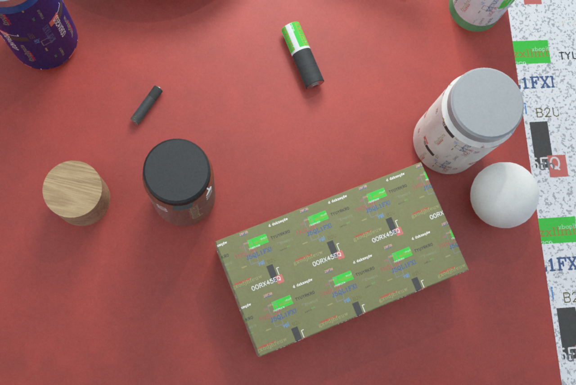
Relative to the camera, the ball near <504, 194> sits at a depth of 27.1 in.
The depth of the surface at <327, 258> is 26.1 in.
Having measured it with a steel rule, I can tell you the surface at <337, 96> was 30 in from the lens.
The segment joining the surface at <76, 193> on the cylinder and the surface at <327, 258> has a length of 9.6 in.
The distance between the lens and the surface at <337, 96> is 30 in.
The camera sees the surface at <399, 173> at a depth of 27 in.
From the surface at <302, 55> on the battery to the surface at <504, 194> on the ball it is 9.8 in.
